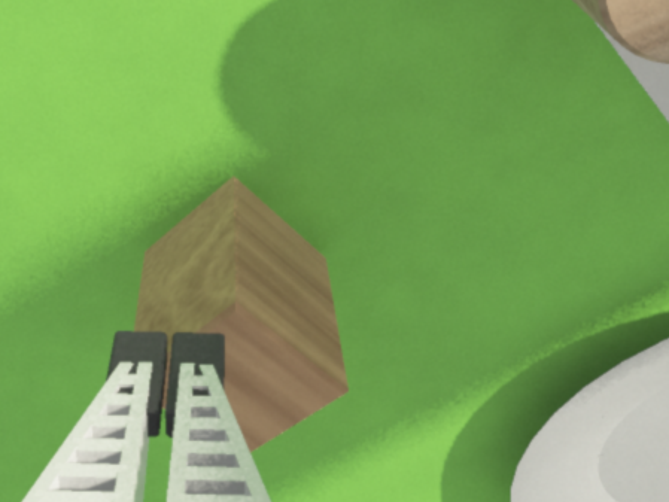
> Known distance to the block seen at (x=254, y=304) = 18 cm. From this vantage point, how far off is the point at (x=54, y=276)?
23.3 cm
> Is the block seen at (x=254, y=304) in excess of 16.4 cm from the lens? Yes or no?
yes
